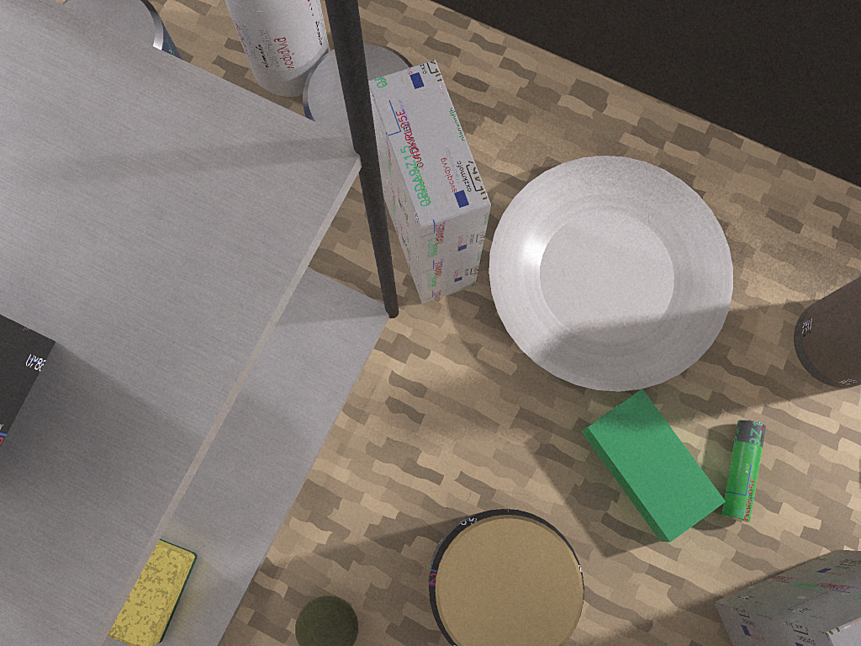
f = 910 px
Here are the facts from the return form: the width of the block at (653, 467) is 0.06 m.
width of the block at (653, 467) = 0.06 m.
